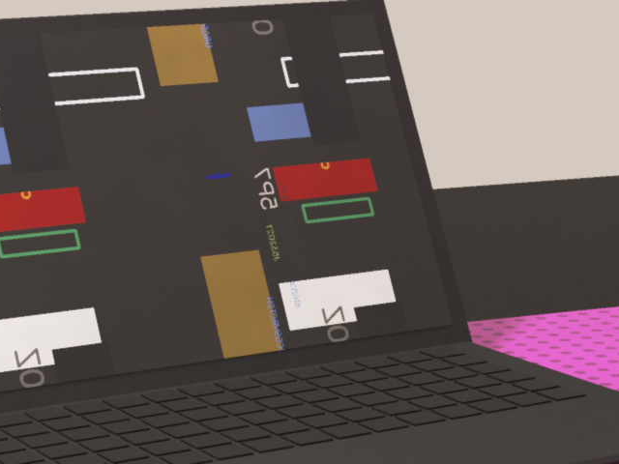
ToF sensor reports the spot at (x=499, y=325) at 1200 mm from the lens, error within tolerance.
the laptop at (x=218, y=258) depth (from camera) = 1054 mm
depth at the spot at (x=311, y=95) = 1109 mm
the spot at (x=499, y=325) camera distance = 1200 mm
